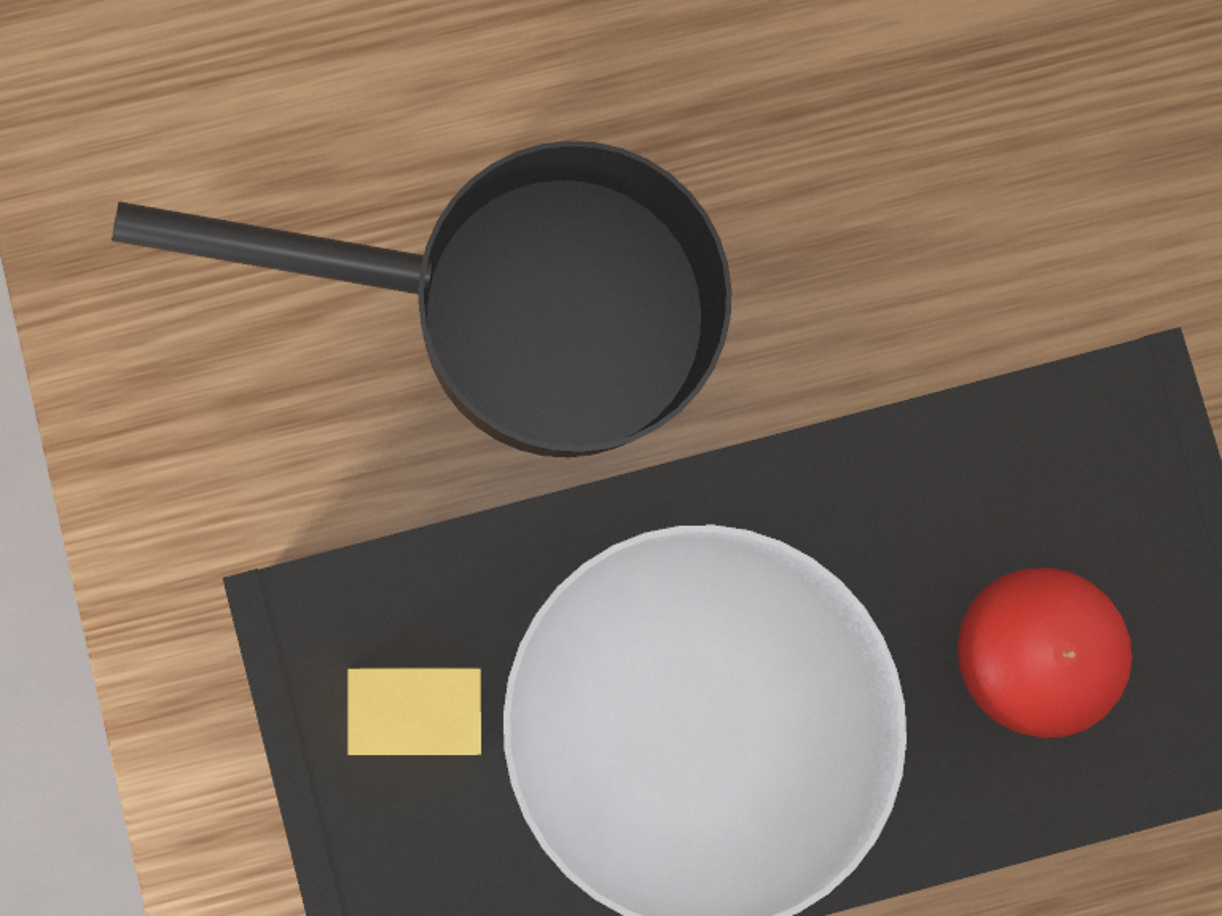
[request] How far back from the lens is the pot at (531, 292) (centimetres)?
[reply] 136 cm
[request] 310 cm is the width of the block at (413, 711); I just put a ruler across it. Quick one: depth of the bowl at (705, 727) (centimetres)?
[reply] 108.5 cm
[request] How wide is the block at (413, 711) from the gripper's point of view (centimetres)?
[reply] About 3.9 cm, going by the photo. Is 310 cm a typo?
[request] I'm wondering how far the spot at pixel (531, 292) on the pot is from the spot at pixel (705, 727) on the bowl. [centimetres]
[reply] 34.7 cm
